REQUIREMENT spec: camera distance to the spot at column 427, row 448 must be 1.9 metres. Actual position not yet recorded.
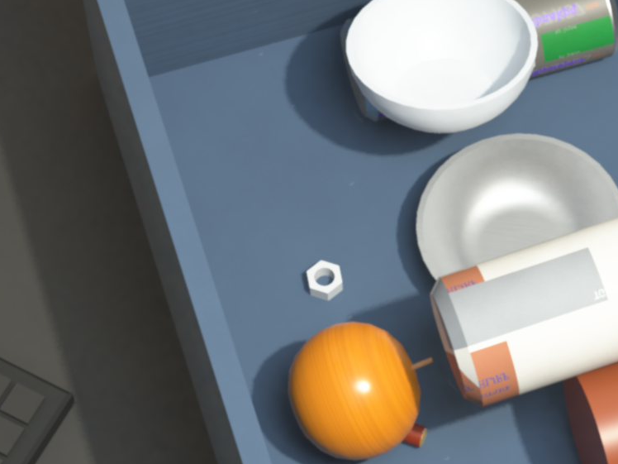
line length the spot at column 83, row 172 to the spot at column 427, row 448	0.23 metres
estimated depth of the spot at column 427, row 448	1.58 metres
